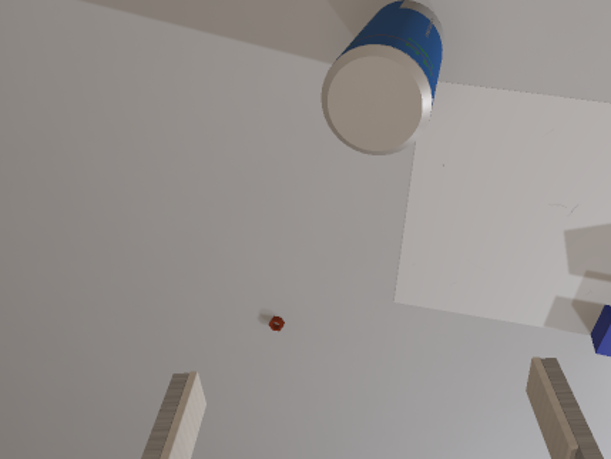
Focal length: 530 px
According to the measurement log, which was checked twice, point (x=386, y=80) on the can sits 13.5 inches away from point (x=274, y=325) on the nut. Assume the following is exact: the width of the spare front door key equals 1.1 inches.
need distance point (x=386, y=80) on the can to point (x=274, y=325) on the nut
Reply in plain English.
From what you told me, 13.5 inches.
